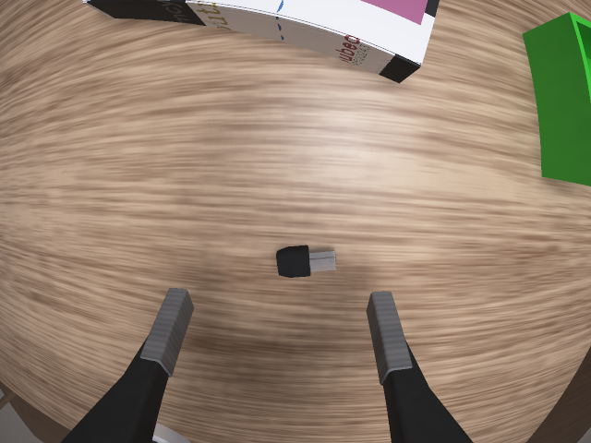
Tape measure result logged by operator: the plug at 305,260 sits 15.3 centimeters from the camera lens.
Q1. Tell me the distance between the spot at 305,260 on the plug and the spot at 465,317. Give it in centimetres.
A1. 13.2 centimeters

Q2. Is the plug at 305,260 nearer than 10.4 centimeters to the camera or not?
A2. no

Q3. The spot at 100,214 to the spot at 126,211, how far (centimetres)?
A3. 2.6 centimeters

